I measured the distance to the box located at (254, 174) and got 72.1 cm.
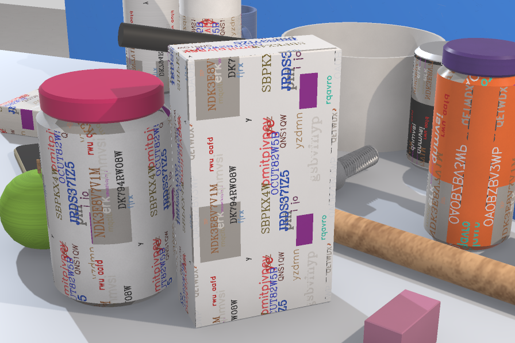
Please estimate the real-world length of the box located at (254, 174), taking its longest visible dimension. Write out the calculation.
Distance = 72.1 cm (from the question)
Endpoints: (254, 39), (265, 313)
Span in the image = sqrt((265 - 254)^2 + (313 - 39)^2) = 274 px
Focal length: about 850 px
True span = distance * span in the image / focal length = 72.1 * 274 / 850 = 23.2 cm
